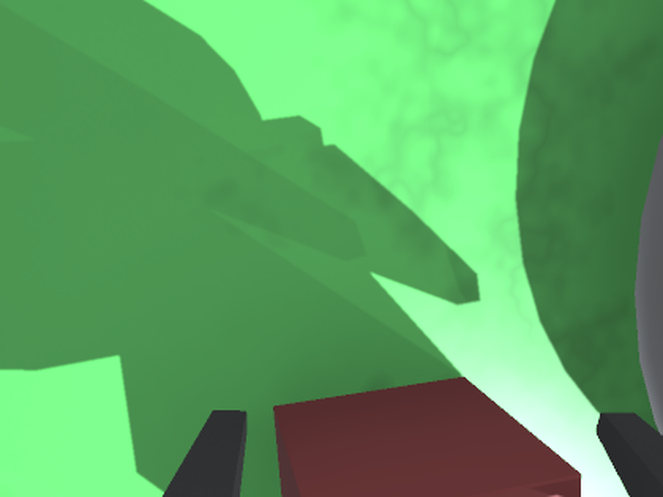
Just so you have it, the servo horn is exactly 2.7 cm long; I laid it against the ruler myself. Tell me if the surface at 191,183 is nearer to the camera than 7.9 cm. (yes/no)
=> No
